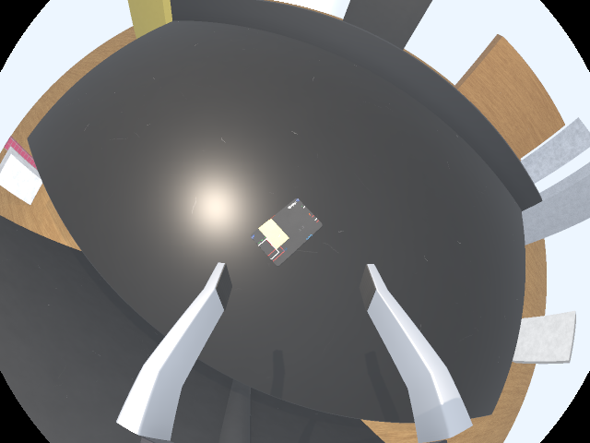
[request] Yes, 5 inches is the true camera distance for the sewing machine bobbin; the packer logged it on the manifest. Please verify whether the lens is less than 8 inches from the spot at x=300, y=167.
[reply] No.
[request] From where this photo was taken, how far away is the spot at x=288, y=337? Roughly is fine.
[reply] 9 inches.
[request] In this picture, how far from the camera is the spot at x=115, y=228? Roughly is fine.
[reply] 9 inches.
